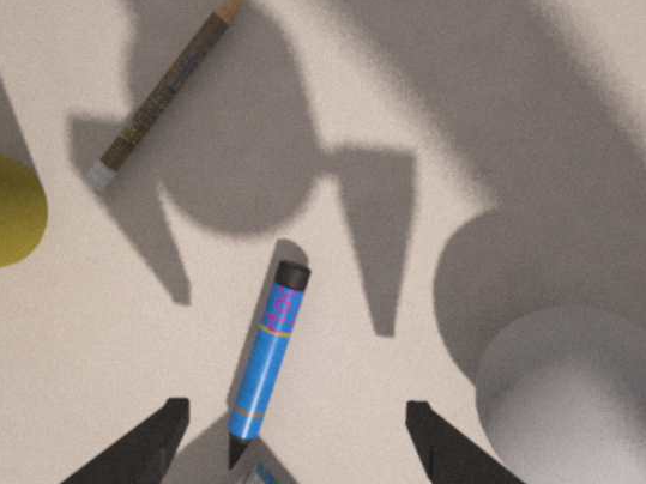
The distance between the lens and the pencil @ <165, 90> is 8.2 inches.
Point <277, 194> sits 8.4 inches from the camera.
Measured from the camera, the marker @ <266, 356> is 7.9 inches away.
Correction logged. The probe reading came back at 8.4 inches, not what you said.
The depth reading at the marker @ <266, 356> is 8.4 inches.
